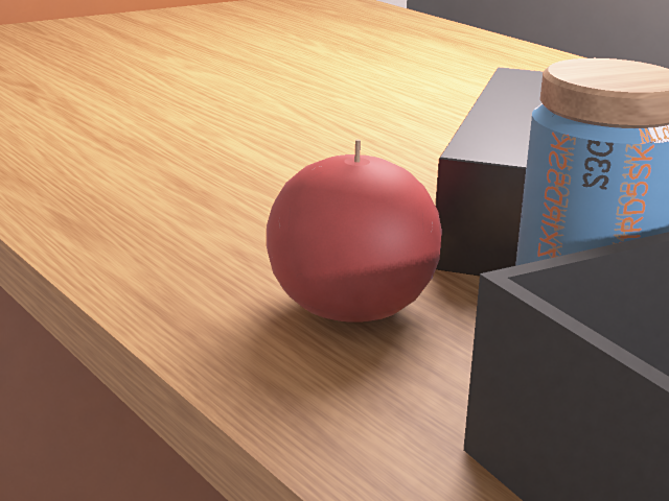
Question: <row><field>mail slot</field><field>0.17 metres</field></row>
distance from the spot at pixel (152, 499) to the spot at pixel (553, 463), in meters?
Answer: roughly 1.11 metres

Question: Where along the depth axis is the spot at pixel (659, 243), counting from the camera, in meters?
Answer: Roughly 0.43 metres from the viewpoint.

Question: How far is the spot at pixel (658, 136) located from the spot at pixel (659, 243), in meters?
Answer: Roughly 0.05 metres in a straight line.

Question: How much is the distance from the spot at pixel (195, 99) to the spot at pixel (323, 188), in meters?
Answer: About 0.4 metres apart.

